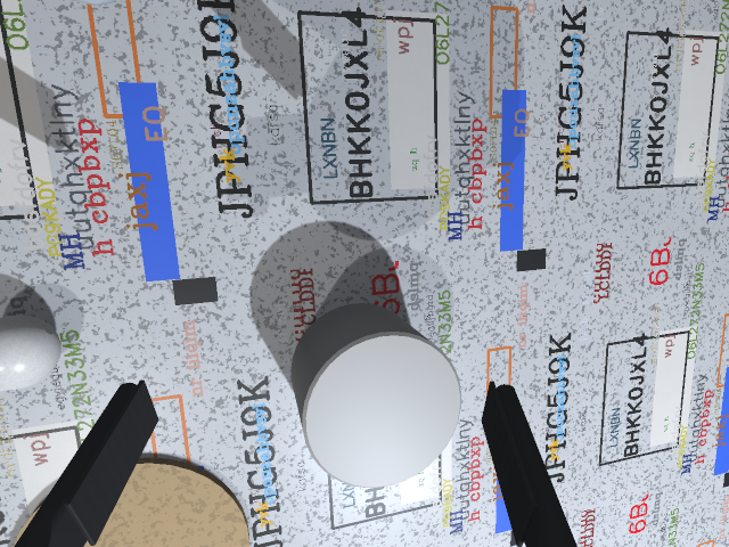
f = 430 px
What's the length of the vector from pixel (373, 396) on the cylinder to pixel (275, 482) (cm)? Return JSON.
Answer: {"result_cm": 7.9}
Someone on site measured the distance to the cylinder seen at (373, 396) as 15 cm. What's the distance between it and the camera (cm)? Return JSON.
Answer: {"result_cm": 15}
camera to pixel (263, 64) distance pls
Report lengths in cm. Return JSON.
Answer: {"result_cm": 16.4}
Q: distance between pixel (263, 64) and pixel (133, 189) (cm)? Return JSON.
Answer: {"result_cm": 6.9}
